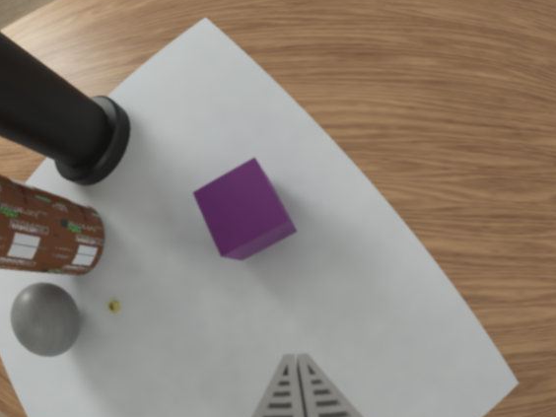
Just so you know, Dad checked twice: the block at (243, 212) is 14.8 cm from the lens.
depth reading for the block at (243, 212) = 14.8 cm
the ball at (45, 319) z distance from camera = 14.9 cm
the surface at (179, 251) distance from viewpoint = 18.7 cm
